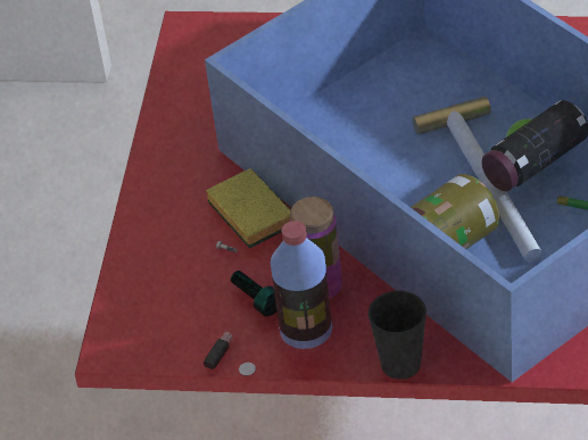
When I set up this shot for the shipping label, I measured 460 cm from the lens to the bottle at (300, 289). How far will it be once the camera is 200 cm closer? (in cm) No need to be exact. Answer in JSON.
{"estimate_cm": 260}
